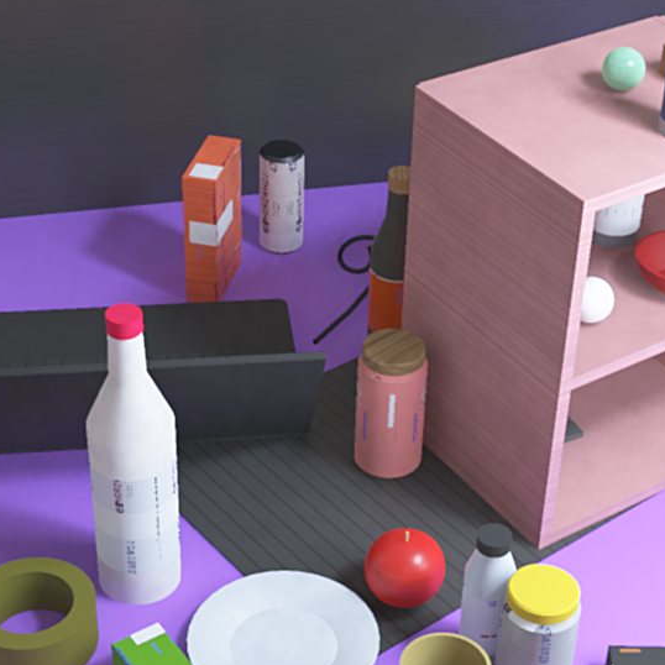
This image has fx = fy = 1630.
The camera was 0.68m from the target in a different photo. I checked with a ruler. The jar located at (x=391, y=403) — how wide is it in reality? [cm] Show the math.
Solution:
Distance from the camera: about 160.9 cm
Edges: (357, 401), (425, 405)
Apparent size = sqrt((425 - 357)^2 + (405 - 401)^2) = 68 px
True size = distance from the camera * apparent size / focal length = 160.9 * 68 / 1630 = 6.7 cm
